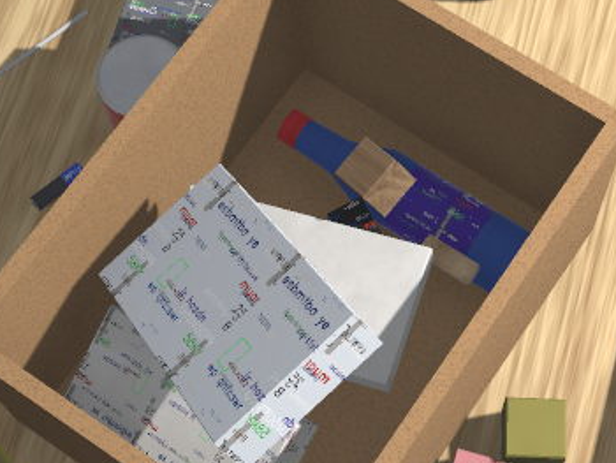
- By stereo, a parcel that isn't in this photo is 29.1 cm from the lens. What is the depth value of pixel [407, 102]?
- I'd estimate 129.2 cm.
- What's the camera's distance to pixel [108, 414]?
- I'd say 118.8 cm.
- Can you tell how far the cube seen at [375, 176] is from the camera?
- It's 114.5 cm away.
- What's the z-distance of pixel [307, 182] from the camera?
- That's 133 cm.
